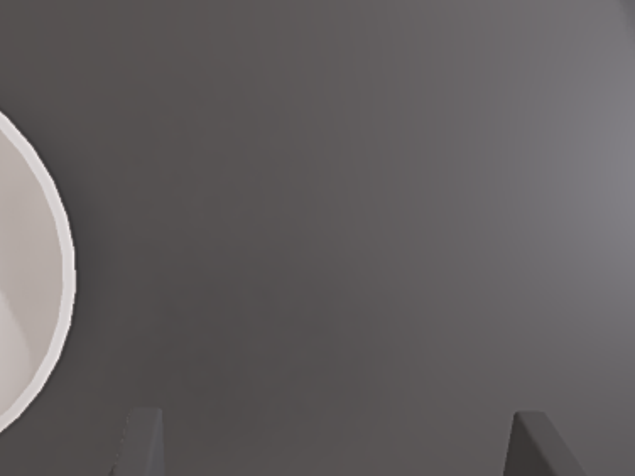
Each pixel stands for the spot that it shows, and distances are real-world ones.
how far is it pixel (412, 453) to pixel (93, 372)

10 cm.

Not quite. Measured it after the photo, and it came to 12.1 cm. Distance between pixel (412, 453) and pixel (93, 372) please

12.1 cm.

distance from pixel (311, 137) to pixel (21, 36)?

10.4 cm.

